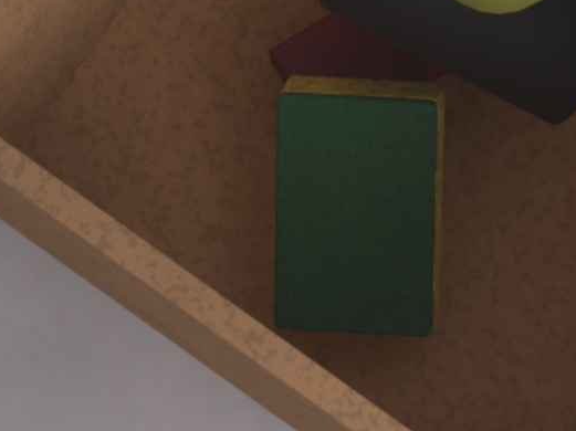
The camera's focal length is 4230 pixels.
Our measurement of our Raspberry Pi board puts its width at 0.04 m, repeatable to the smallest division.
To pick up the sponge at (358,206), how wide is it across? roughly 0.07 m
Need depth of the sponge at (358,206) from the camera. roughly 1.76 m
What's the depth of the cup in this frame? roughly 1.73 m
